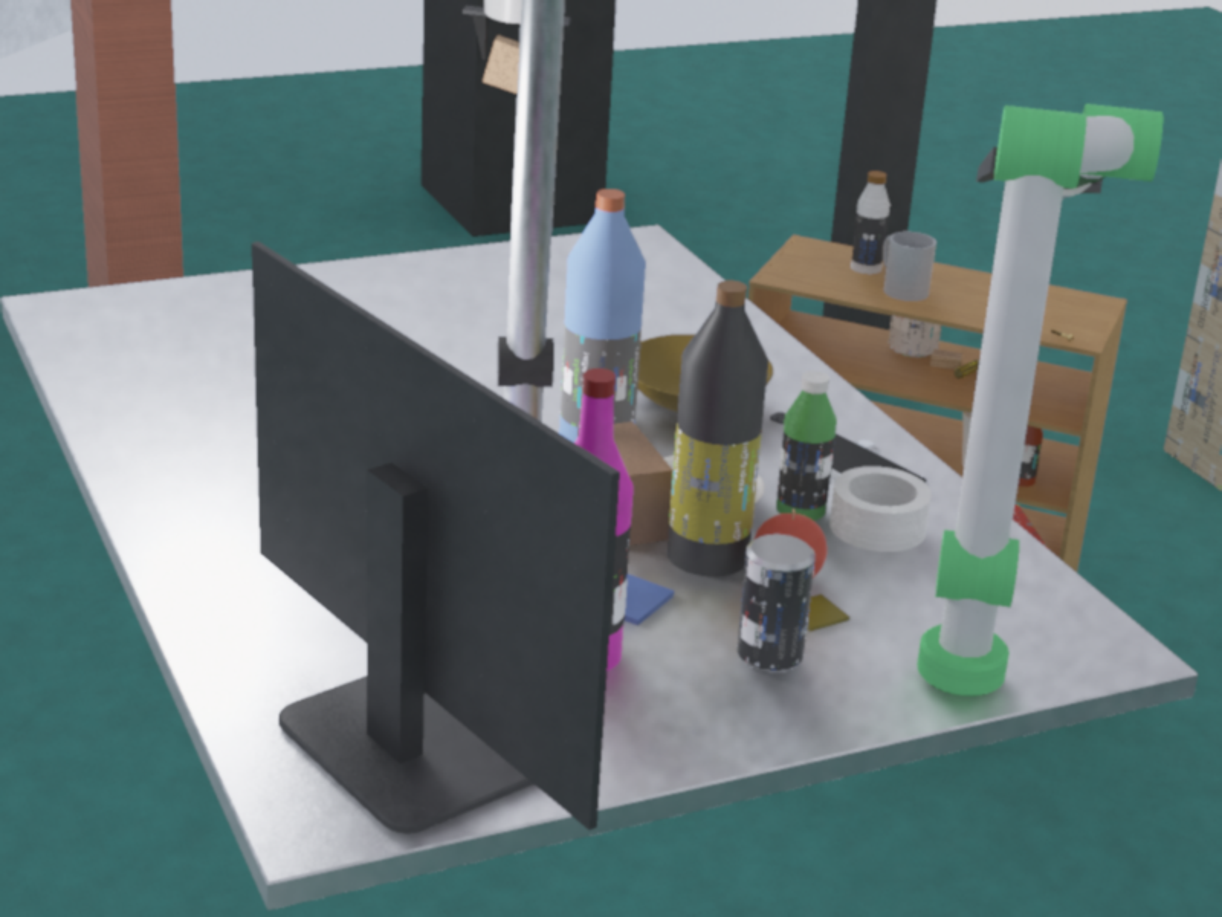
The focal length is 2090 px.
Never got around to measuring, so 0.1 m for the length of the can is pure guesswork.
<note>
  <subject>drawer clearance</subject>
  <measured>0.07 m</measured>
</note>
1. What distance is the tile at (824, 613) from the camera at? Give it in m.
2.13
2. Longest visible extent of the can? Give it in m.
0.13
